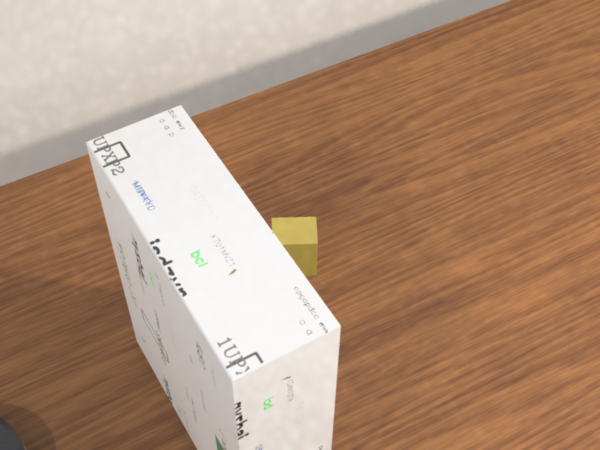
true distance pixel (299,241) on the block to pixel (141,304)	144mm.
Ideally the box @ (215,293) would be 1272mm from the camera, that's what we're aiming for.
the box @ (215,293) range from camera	421mm.
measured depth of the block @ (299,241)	645mm.
